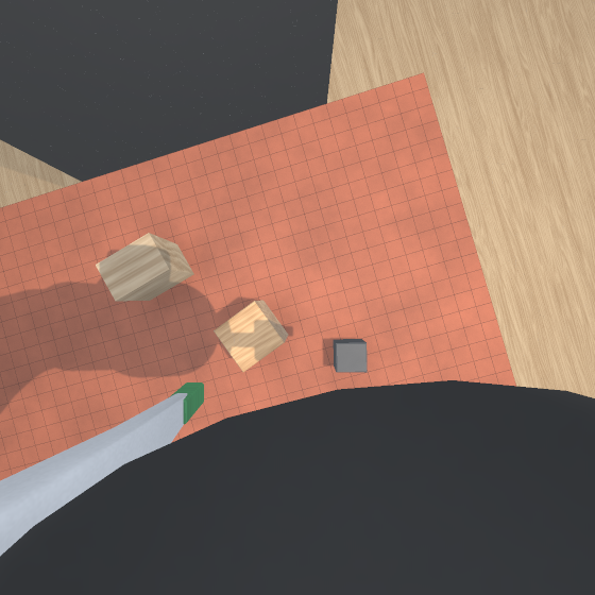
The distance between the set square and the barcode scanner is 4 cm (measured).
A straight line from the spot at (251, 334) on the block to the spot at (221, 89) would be 59 cm long.
